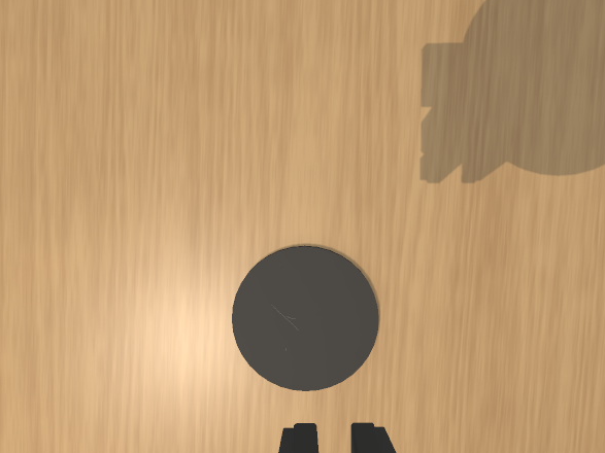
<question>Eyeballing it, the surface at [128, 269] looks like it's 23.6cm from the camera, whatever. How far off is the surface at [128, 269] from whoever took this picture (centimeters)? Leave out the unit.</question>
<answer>36.7</answer>
